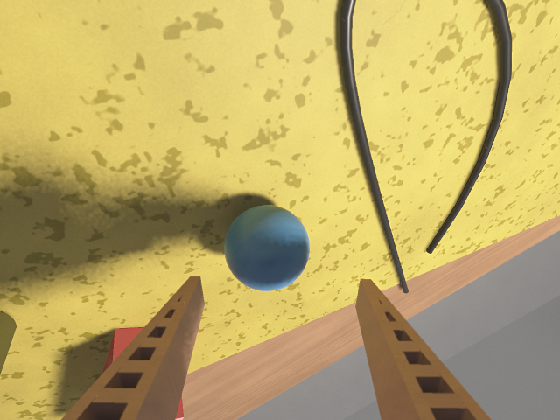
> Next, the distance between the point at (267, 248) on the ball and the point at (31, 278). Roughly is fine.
Around 0.11 m.
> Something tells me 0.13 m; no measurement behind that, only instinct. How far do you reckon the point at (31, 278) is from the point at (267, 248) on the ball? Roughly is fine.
Around 0.11 m.
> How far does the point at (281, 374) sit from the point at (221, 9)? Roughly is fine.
Around 0.32 m.
